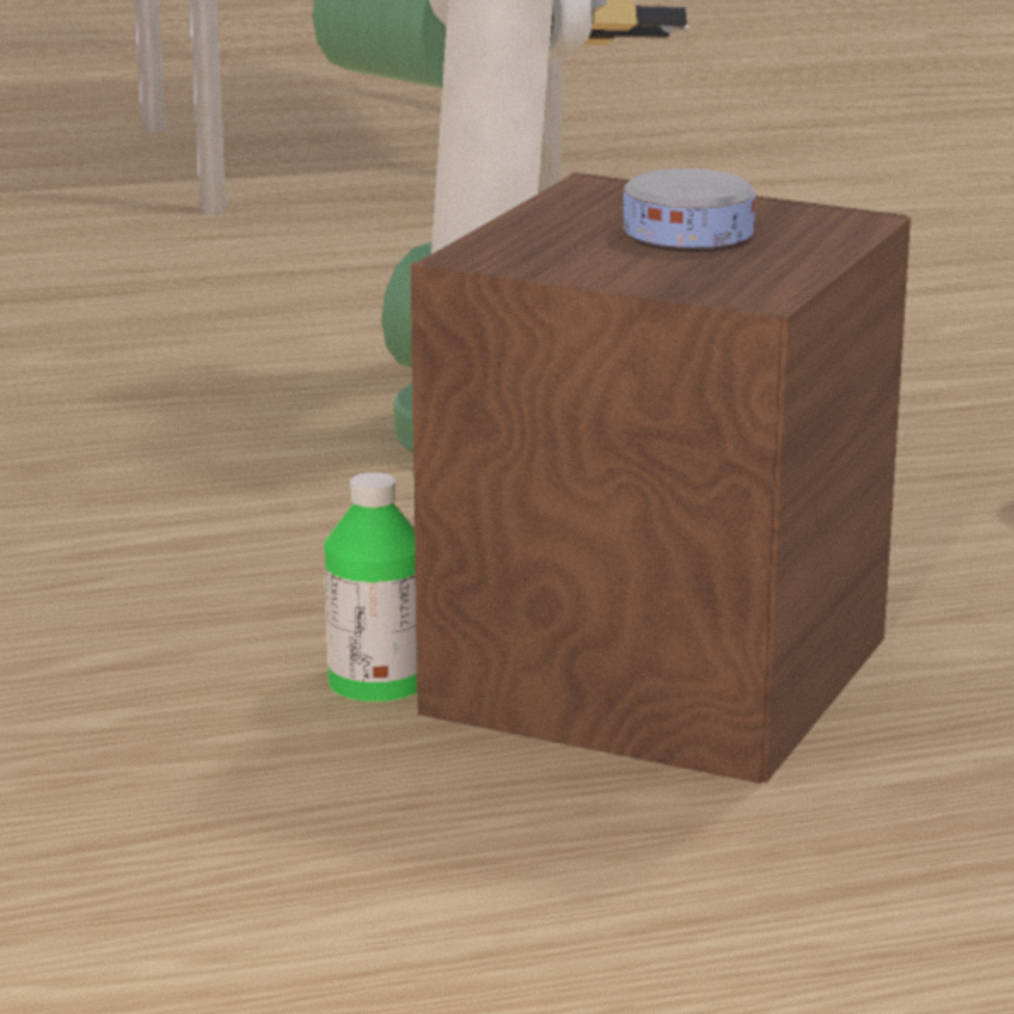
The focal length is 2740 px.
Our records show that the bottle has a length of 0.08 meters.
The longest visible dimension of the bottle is 0.08 meters.
